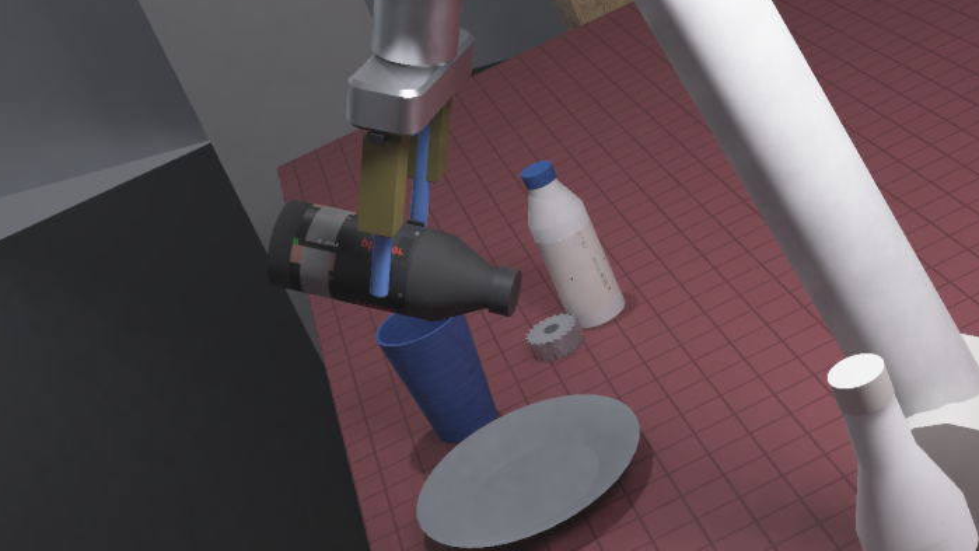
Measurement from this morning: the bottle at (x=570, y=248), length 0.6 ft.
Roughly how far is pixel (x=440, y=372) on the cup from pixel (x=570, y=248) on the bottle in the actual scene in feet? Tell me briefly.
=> It comes to 0.7 ft.
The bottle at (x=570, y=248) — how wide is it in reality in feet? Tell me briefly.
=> 0.2 ft
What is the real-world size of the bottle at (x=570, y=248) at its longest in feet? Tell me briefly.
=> It's 0.6 ft long.
